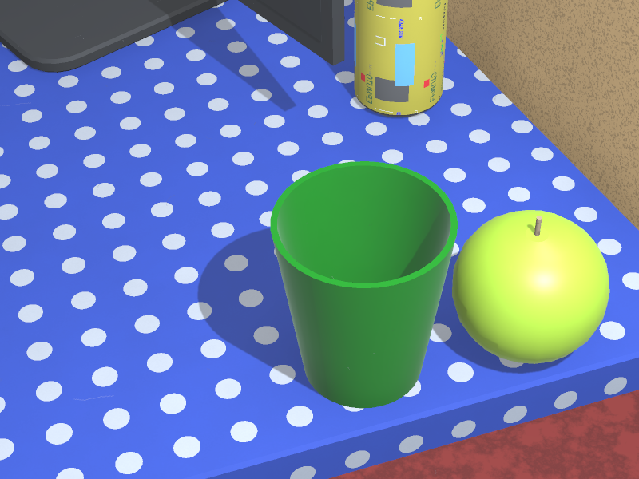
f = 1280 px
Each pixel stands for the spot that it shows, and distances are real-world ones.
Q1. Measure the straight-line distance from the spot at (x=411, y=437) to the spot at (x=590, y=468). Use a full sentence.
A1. Taking depth into account, the spot at (x=411, y=437) and the spot at (x=590, y=468) are 1.171 m apart.

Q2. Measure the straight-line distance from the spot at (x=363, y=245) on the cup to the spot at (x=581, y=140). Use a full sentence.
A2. As the crow flies, the spot at (x=363, y=245) on the cup to the spot at (x=581, y=140) is 0.168 m.

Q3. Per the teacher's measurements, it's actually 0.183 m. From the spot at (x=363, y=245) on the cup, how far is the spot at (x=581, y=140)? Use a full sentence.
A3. The 3D distance between the spot at (x=363, y=245) on the cup and the spot at (x=581, y=140) comes to 0.183 m.

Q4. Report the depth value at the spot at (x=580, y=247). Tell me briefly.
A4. The spot at (x=580, y=247) sits 0.637 m from the camera.

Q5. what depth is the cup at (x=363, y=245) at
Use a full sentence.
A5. Along the camera's viewing axis, the cup at (x=363, y=245) is 0.665 m out.

